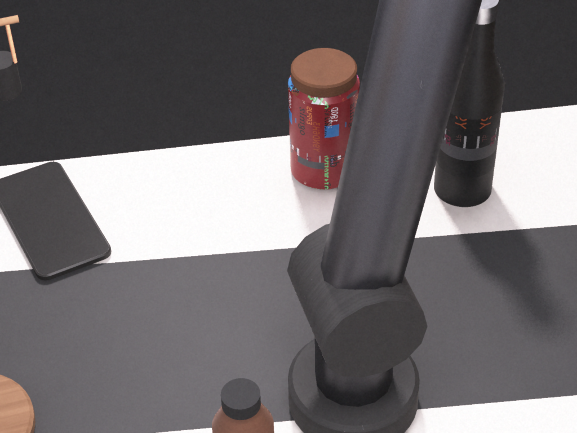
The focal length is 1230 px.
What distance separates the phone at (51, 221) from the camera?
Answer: 124.7 cm
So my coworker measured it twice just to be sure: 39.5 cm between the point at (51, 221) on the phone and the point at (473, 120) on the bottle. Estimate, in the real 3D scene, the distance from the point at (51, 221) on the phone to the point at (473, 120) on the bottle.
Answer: 39.5 cm
